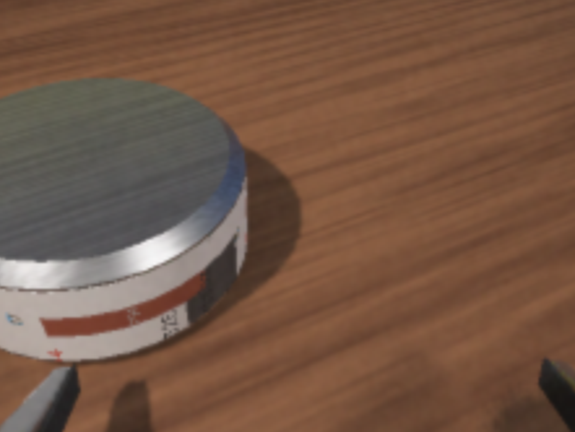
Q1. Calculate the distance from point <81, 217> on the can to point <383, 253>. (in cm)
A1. 8.8 centimeters.

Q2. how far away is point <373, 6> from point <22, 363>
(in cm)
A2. 24.4 centimeters.

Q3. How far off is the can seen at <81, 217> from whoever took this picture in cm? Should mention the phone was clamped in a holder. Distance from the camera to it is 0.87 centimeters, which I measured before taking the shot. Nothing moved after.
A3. About 13.7 centimeters, going by the photo. Is 0.87 centimeters a typo?

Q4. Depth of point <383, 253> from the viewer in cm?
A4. 18.1 centimeters.

